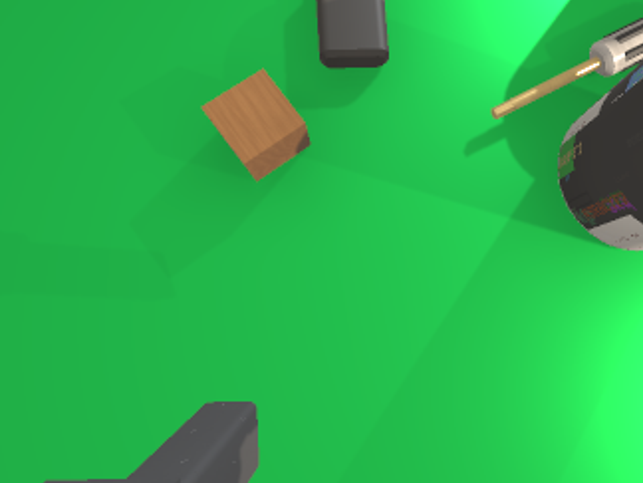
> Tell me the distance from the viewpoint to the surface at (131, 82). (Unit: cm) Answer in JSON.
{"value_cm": 26}
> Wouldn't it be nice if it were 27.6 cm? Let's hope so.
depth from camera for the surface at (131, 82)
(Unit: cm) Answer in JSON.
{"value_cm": 26}
